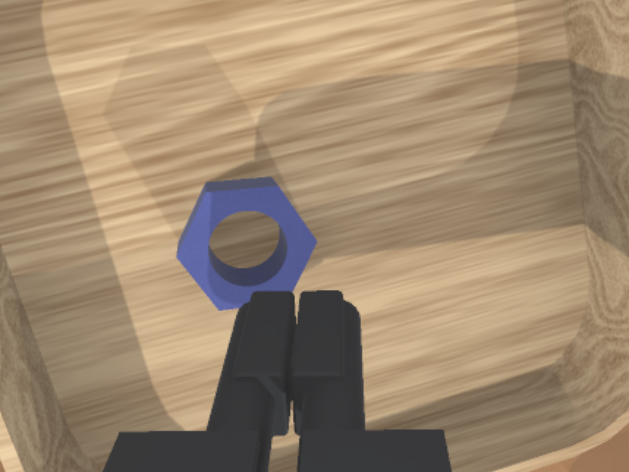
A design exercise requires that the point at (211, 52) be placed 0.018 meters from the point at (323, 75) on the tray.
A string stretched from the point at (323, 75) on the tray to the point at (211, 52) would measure 0.031 meters.
